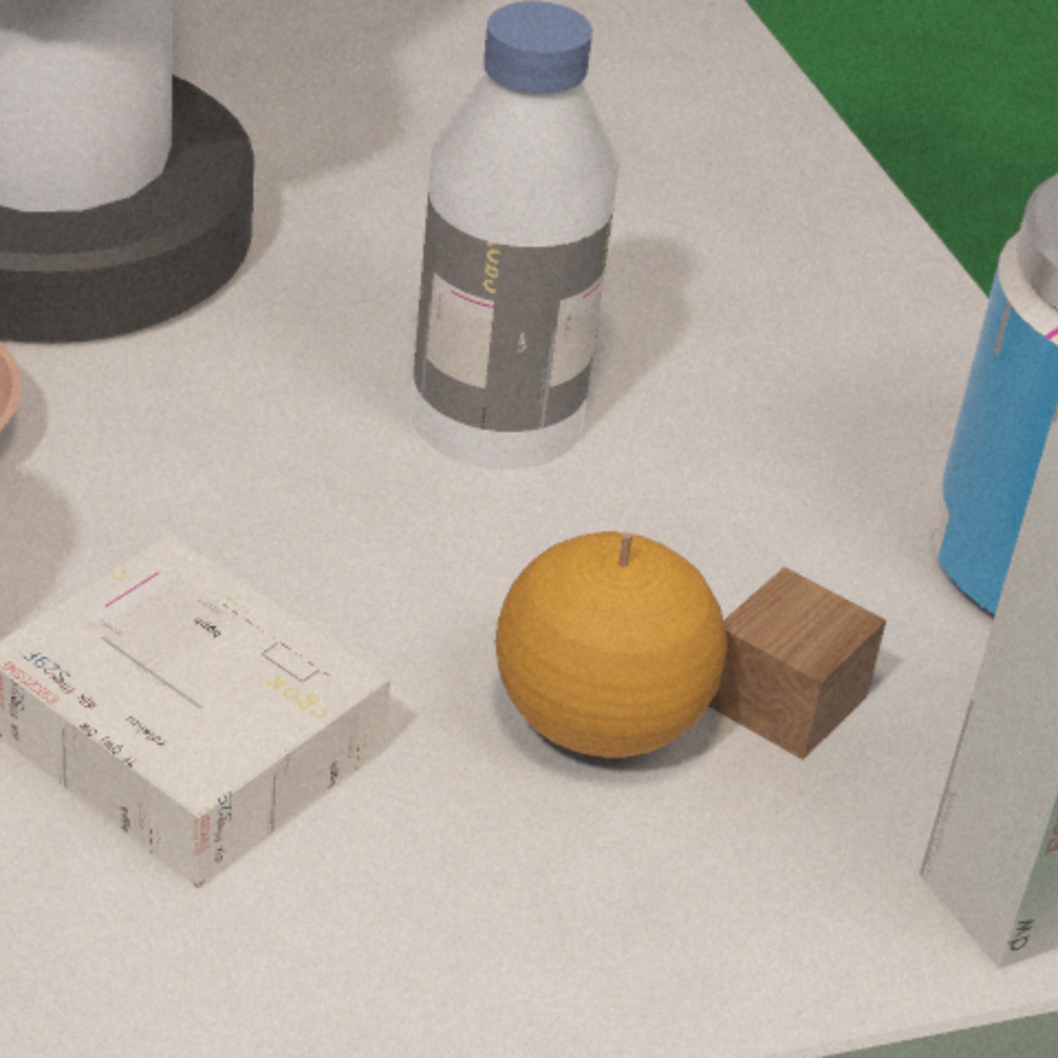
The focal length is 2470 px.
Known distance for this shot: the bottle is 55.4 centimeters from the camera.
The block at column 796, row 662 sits 51.2 centimeters from the camera.
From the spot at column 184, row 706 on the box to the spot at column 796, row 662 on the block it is 12.8 centimeters.
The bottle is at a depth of 55.4 centimeters.
